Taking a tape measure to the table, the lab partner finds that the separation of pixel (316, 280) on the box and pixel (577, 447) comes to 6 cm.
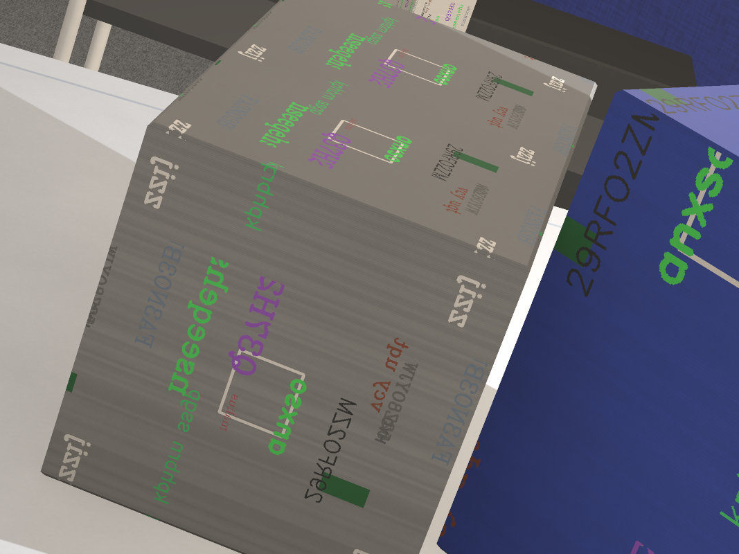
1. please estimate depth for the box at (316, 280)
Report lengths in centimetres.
Along the camera's viewing axis, the box at (316, 280) is 37.2 cm out.
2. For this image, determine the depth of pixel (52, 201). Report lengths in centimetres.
Along the camera's viewing axis, pixel (52, 201) is 50.8 cm out.
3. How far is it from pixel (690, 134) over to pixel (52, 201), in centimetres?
Going straight from pixel (690, 134) to pixel (52, 201) covers 18.6 cm.
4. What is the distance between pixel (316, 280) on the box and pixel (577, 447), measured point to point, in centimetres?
As the crow flies, pixel (316, 280) on the box to pixel (577, 447) is 6 cm.
